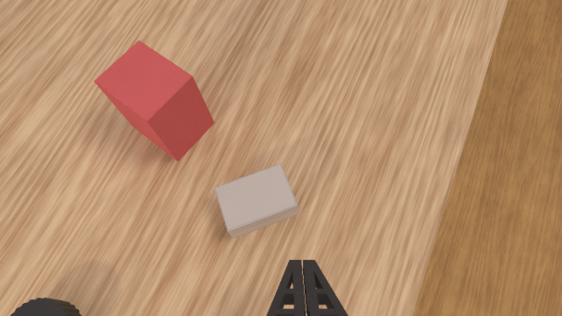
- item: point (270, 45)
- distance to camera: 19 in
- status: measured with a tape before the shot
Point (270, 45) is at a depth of 19 in.
